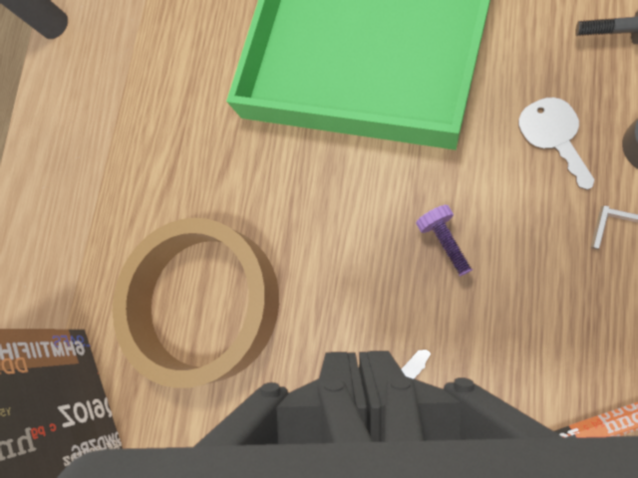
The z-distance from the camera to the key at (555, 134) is 22.9 cm.
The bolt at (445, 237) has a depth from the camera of 22.3 cm.
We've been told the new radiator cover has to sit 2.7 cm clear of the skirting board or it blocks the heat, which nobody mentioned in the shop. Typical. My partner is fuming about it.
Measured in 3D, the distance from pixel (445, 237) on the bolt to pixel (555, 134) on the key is 8.2 cm.
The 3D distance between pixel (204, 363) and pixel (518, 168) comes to 20.9 cm.
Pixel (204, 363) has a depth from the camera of 25.4 cm.
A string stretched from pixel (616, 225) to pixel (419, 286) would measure 10.2 cm.
